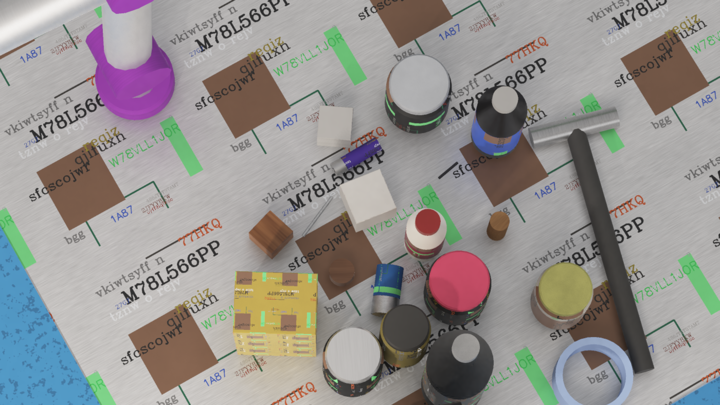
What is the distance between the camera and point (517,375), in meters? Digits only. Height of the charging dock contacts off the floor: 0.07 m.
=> 3.05
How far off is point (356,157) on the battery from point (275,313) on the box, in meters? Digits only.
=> 0.29
